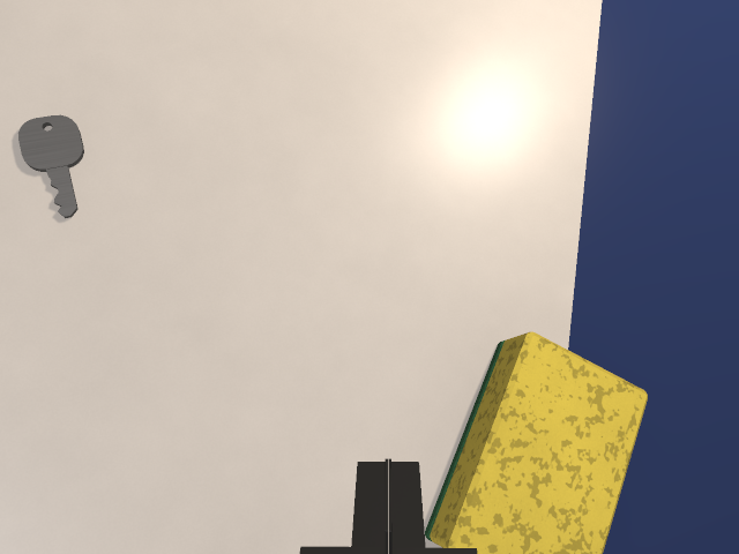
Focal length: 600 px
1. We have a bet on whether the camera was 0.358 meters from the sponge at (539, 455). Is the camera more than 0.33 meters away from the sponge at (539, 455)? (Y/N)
N
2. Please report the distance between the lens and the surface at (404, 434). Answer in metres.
It's roughly 0.265 meters from the lens.
